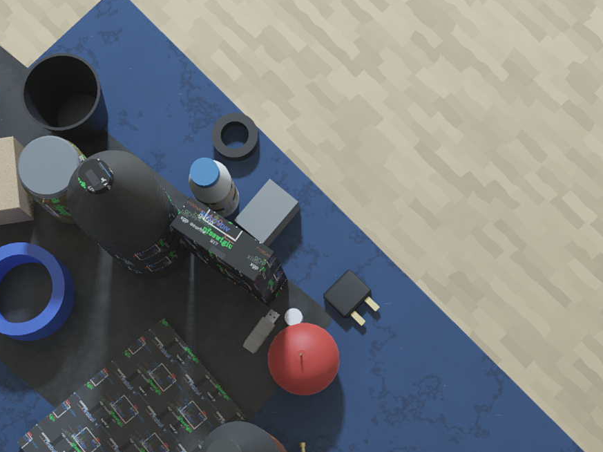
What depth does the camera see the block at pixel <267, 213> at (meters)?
Approximately 1.56 metres
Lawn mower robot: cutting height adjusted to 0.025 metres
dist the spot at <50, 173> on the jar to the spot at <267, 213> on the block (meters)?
Approximately 0.24 metres
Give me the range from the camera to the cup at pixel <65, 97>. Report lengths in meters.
Approximately 1.63 metres
